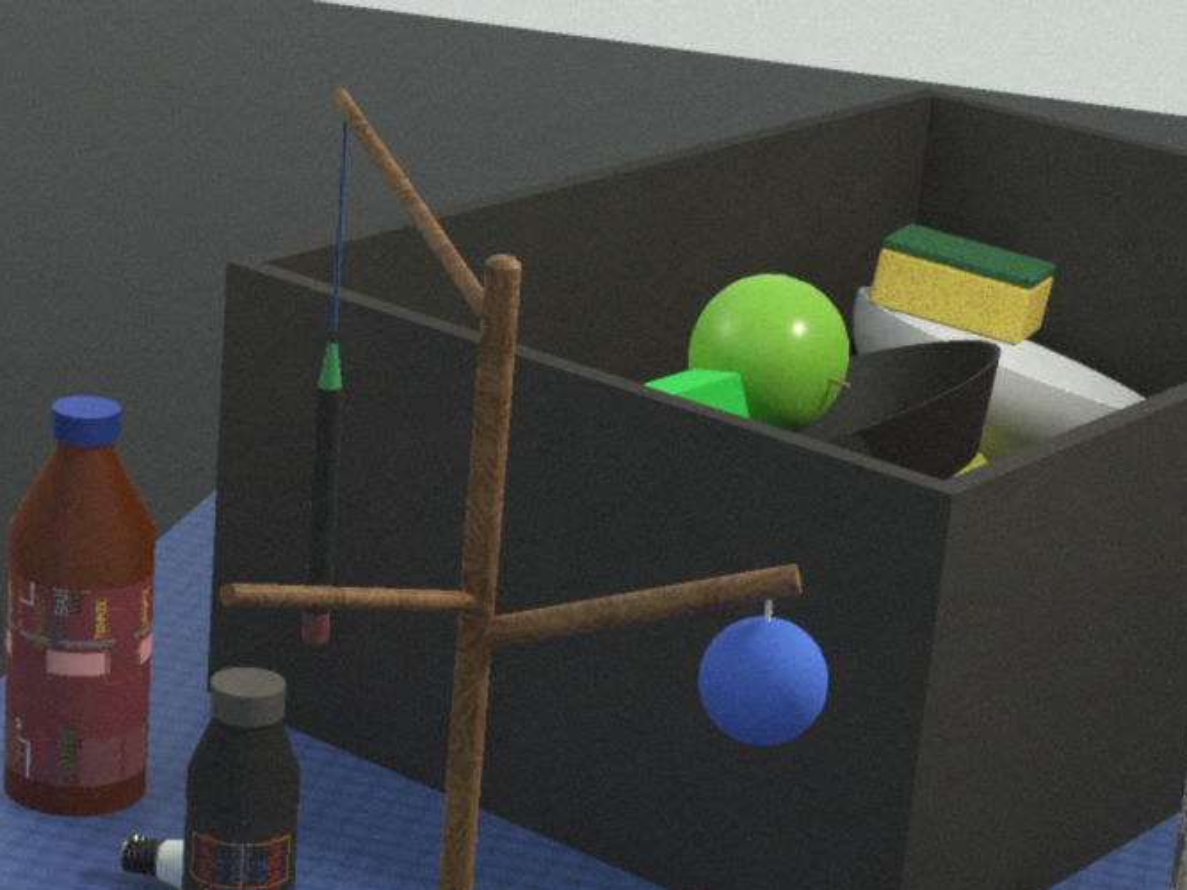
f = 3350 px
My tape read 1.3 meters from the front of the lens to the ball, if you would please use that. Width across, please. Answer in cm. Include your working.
Distance from the camera = 130.0 cm (your figure)
Opposite edges: (700, 681), (826, 681)
Size in pixels = 826 − 700 = 126 px
Physical size = distance from the camera × size in pixels ÷ focal length = 130.0 × 126 ÷ 3350 = 4.9 cm
